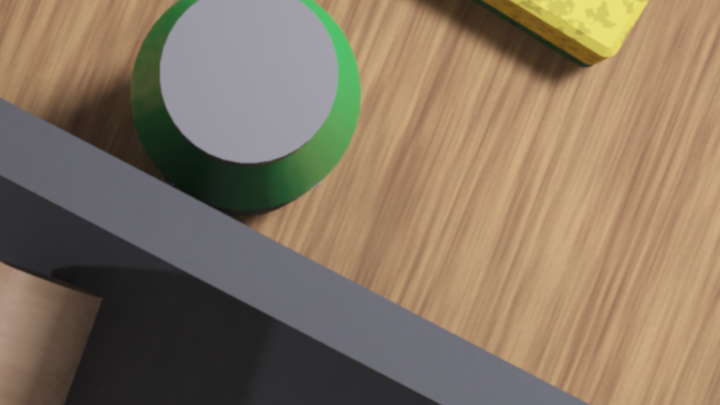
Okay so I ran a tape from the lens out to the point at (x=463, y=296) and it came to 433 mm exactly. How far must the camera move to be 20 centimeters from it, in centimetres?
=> 23.3 centimeters
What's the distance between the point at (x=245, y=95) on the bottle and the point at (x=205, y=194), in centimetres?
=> Roughly 4 centimeters
